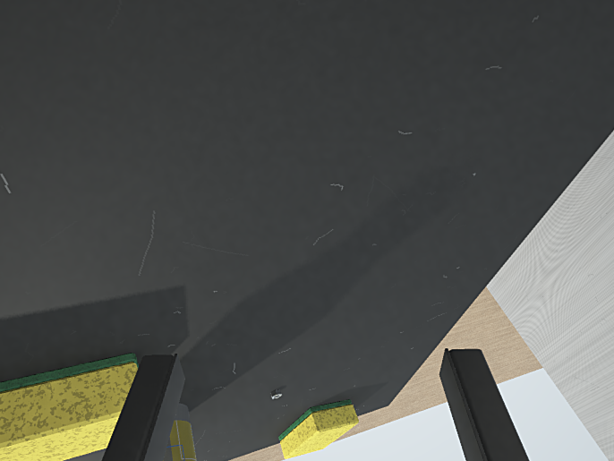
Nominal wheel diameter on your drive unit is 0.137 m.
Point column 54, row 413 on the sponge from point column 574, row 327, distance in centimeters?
72.6
